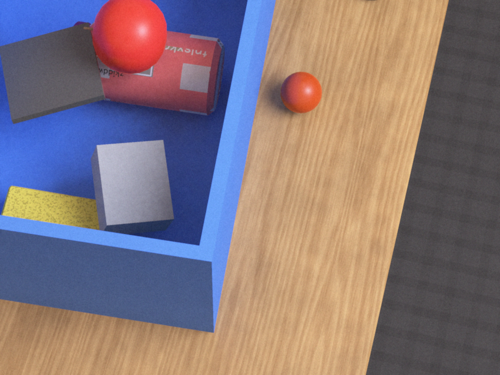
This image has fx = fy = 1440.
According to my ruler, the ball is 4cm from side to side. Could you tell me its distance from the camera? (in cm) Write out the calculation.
Real size = 4.0 cm (your figure)
Opposite edges: (280, 92), (321, 92)
Size in the image = 321 - 280 = 41 px
Distance = focal length * real size / size in the image = 1440 * 4.0 / 41 = 140.5 cm
